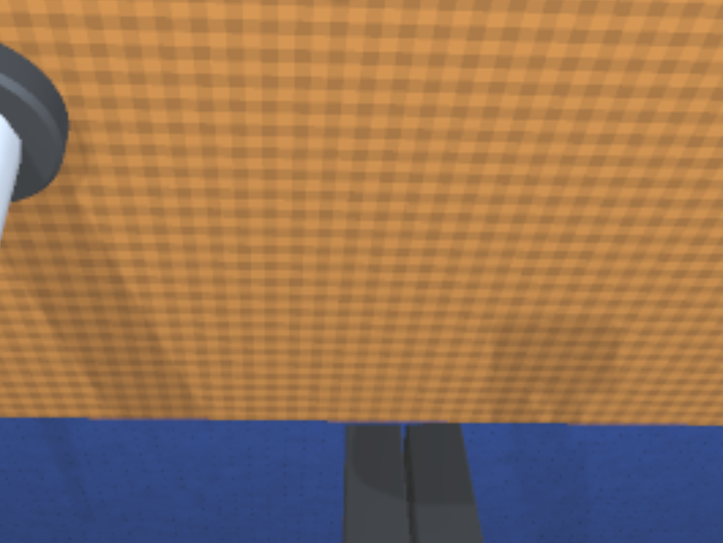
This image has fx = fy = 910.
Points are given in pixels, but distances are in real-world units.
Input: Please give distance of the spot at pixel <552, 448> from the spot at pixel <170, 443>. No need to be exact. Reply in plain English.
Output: About 106 cm apart.
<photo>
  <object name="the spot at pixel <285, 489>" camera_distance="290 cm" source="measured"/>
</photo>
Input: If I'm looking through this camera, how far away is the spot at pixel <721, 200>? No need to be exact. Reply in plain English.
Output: 51 cm.
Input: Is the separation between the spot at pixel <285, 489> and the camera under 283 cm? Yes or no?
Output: No
